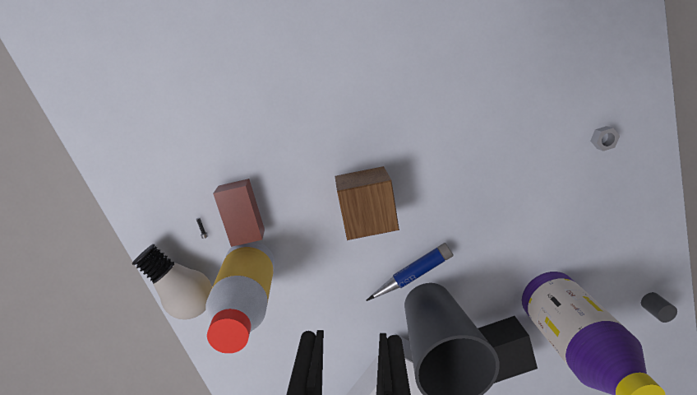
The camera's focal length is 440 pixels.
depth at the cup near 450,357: 0.421 metres
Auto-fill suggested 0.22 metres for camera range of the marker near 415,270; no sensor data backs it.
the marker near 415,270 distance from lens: 0.432 metres
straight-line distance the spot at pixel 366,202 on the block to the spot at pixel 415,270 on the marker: 0.103 metres
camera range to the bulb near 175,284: 0.393 metres
